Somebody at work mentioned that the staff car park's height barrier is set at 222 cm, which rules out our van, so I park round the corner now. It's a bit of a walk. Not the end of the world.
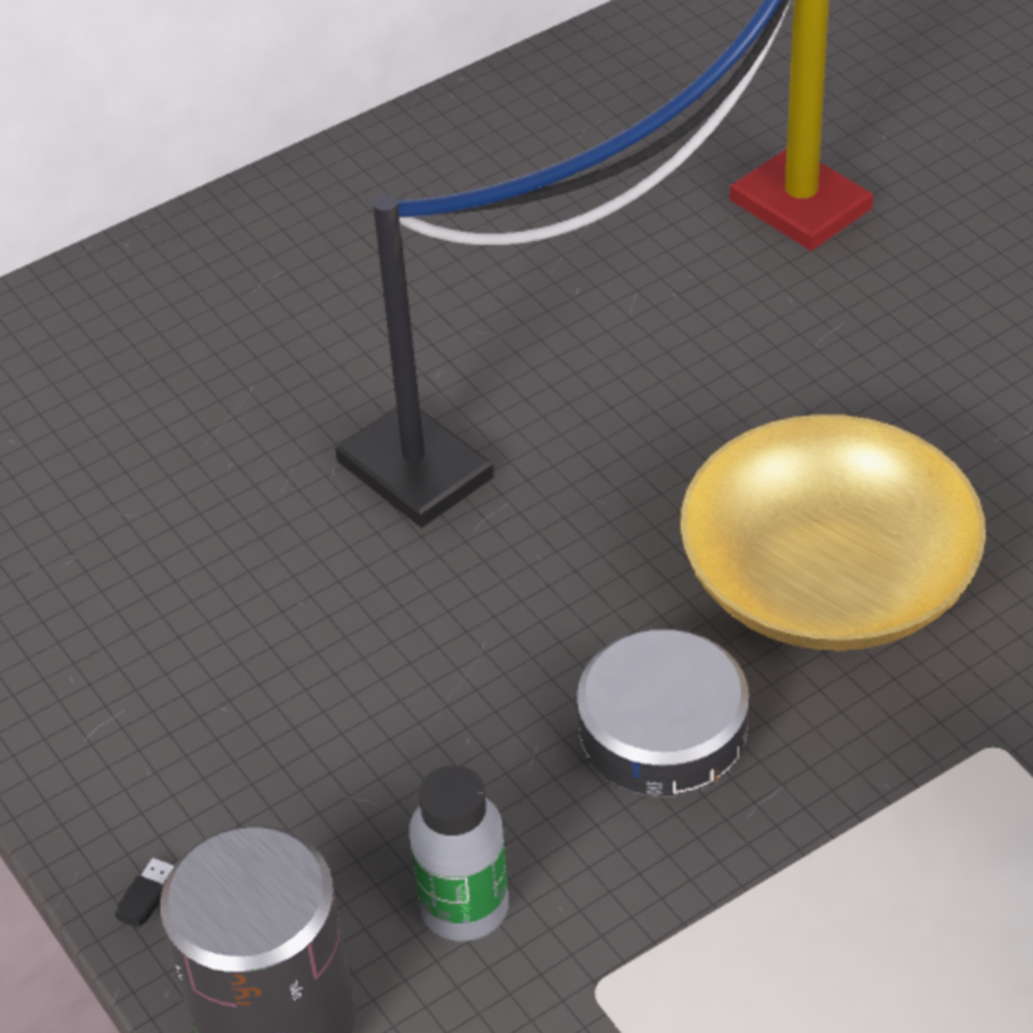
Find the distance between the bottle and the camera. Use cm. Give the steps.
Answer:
Actual size: about 4.1 cm
Opposite edges: (412, 858), (503, 847)
Size in pixels = sqrt((503 - 412)^2 + (858 - 847)^2) = 92 px
Focal length: about 2450 px
Distance from the camera = focal length * actual size / size in pixels = 2450 * 4.1 / 92 = 109.2 cm
